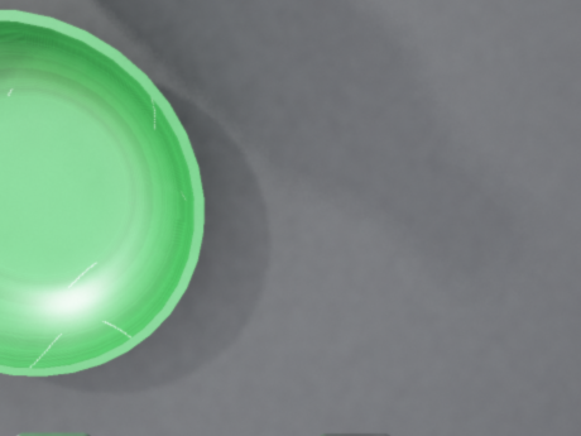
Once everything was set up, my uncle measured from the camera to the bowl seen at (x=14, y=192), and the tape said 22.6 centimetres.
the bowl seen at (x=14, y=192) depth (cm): 22.6
